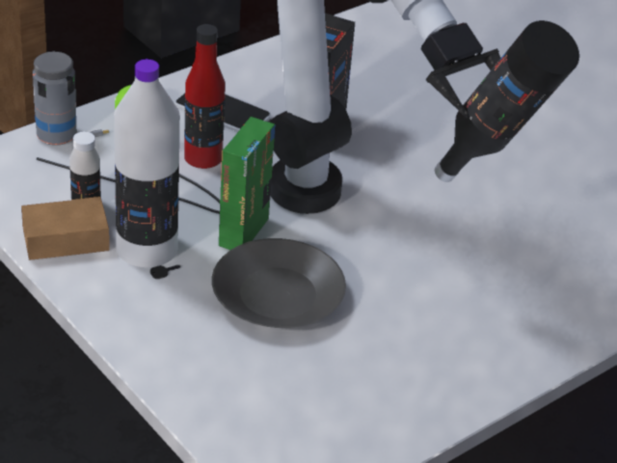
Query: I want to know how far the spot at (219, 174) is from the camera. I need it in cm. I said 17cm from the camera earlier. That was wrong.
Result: 234cm
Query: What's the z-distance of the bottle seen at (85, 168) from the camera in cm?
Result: 219cm
